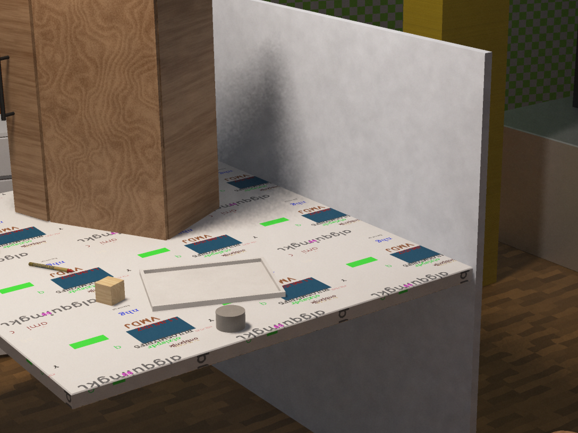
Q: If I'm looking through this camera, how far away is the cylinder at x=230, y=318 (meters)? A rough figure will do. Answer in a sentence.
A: It's about 2.3m away.
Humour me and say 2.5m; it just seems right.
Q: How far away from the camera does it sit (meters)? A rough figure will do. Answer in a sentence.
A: The camera is 2.3m from the cylinder at x=230, y=318.
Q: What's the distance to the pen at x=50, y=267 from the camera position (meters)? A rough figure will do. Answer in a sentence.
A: The pen at x=50, y=267 sits about 2.6m away.
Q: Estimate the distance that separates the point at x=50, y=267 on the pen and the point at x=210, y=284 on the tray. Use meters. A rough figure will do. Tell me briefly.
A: Roughly 0.4m in a straight line.
